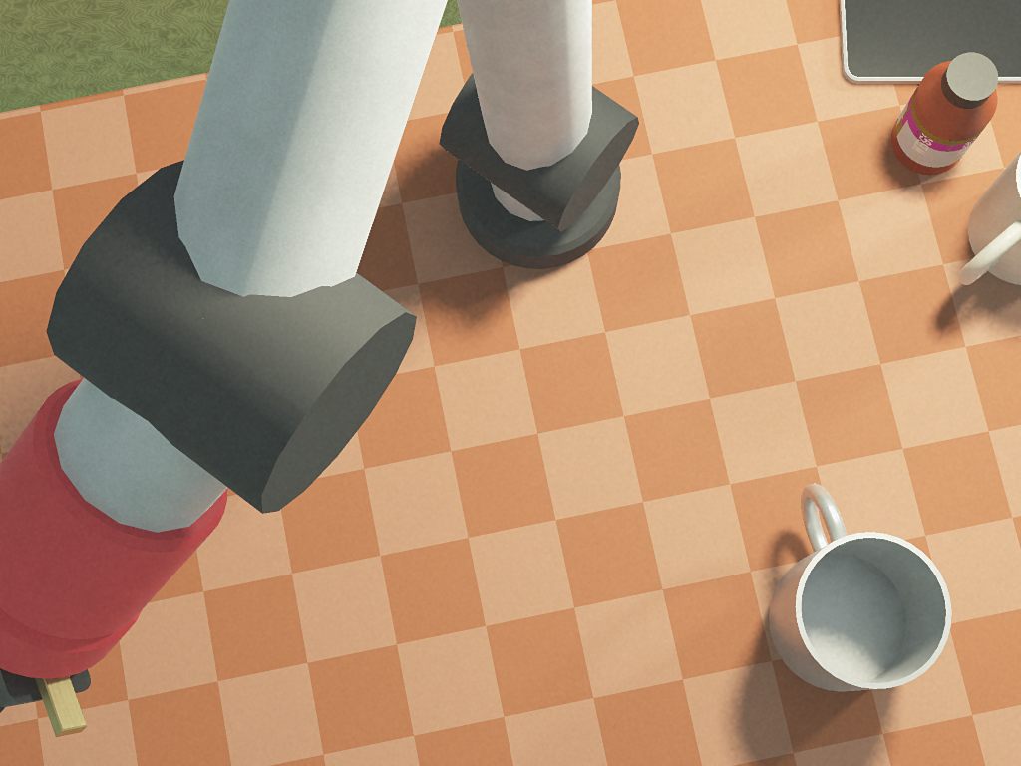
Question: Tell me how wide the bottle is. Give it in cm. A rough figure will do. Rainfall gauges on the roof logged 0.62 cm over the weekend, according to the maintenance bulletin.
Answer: 5 cm

